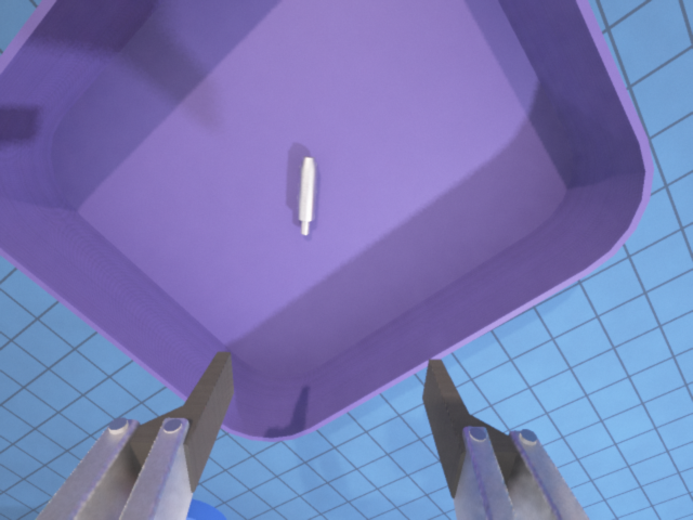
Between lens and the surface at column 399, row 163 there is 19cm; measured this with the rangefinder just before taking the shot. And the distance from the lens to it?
19cm
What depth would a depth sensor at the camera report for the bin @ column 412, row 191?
19.6cm
